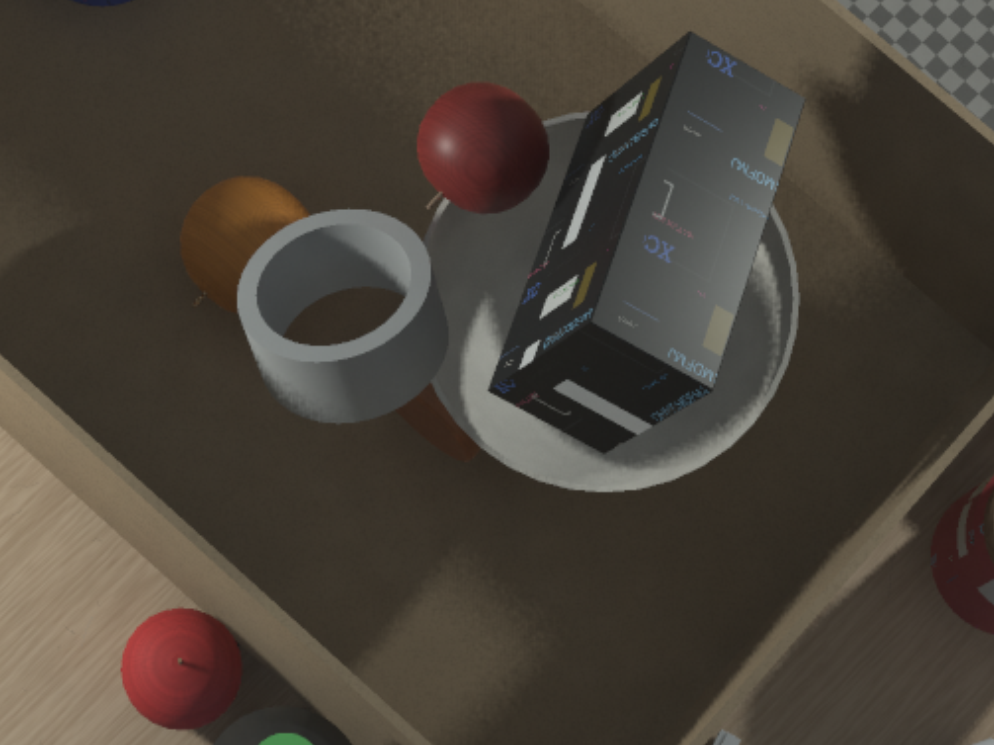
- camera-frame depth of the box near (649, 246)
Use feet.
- Depth: 4 ft.
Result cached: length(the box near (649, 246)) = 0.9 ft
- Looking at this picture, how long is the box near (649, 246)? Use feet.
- 0.9 ft.
